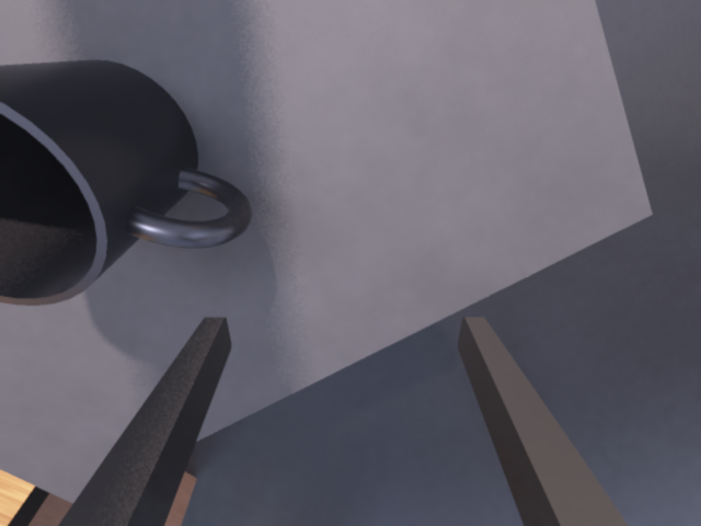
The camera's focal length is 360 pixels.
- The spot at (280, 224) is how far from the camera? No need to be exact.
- 20 centimetres
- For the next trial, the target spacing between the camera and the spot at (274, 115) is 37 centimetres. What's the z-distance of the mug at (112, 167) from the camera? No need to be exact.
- 12 centimetres
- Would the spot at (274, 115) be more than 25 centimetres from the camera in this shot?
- no
